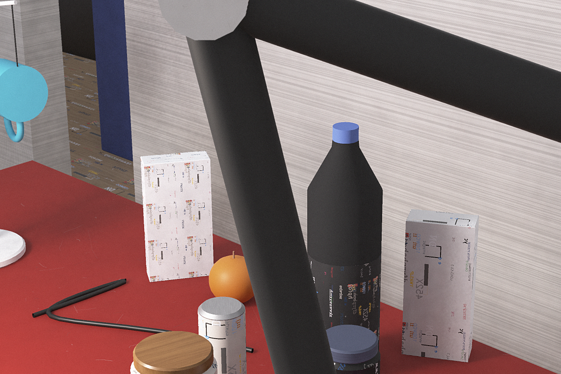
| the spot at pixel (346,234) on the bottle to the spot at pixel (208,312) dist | 0.18 m. |
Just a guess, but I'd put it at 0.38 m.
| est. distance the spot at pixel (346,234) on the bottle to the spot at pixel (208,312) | 0.18 m. |
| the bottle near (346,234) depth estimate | 1.4 m. |
